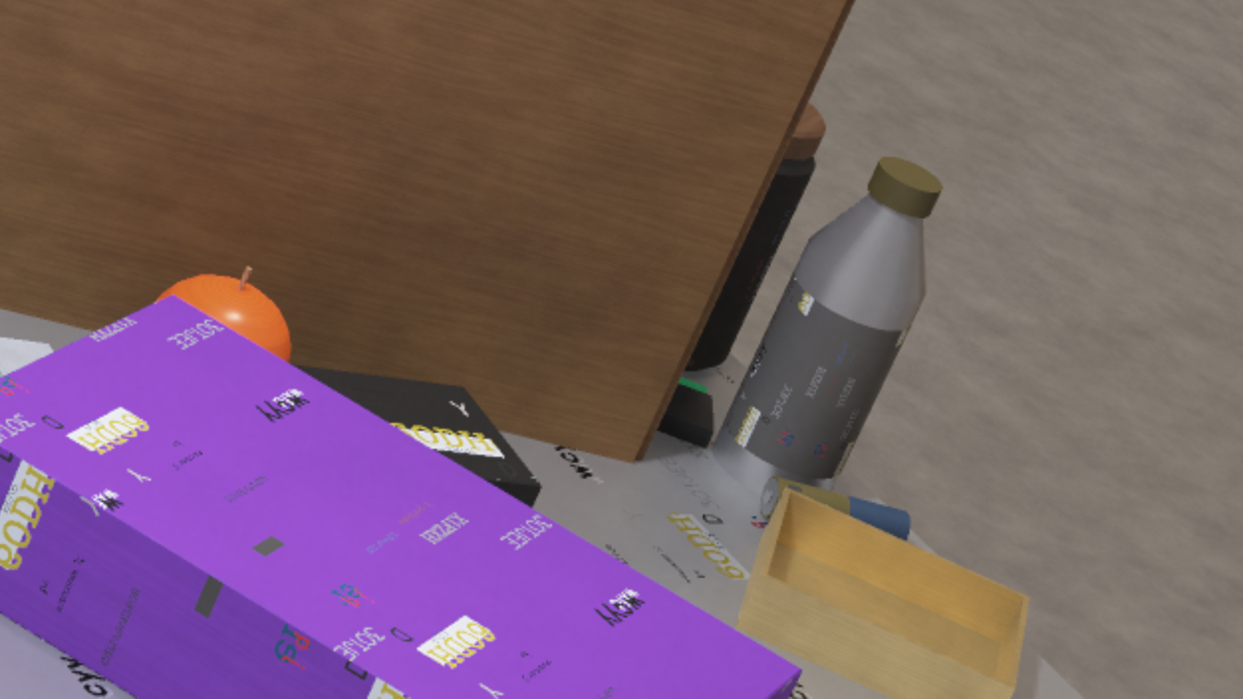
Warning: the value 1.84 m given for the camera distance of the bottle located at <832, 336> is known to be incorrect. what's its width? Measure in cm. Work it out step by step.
Depth: about 223.3 cm
Edges: (781, 302), (896, 356)
Size in pixels = sqrt((896 - 781)^2 + (356 - 302)^2) = 127 px
Focal length: about 5150 px
True size = depth * size in pixels / focal length = 223.3 * 127 / 5150 = 5.5 cm
